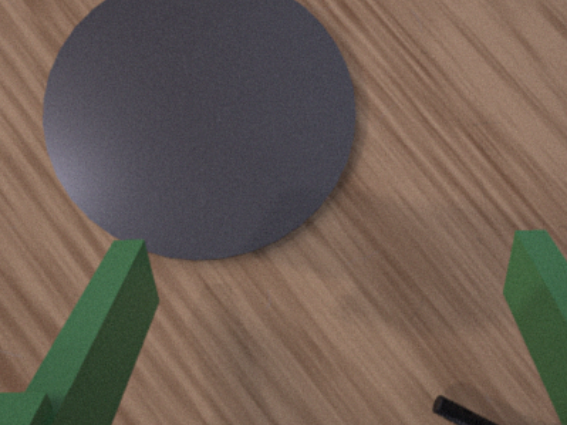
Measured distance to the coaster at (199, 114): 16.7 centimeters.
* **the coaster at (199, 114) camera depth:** 16.7 centimeters
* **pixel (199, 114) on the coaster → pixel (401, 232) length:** 7.5 centimeters
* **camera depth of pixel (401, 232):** 16.6 centimeters
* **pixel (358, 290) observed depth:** 16.2 centimeters
